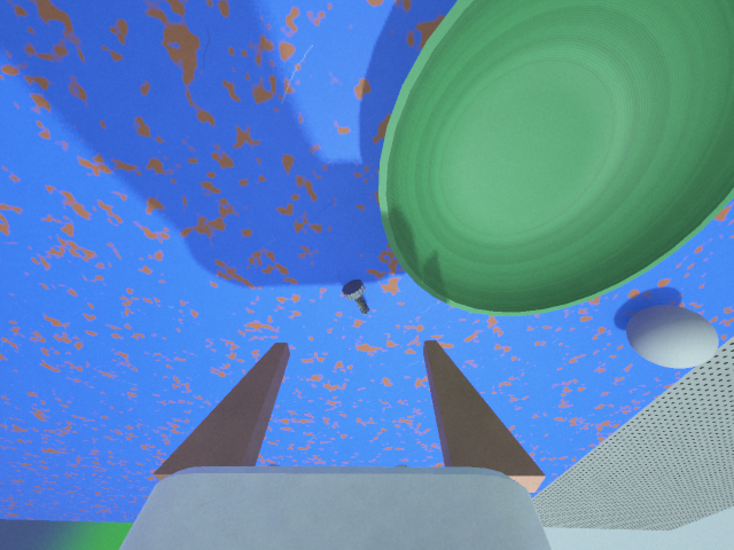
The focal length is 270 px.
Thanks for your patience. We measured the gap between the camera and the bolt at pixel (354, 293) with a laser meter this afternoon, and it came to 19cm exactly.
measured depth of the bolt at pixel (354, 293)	19cm.
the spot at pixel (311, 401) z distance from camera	30cm.
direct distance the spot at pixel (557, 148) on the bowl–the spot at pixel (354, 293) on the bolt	14cm.
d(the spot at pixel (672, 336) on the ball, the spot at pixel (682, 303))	5cm.
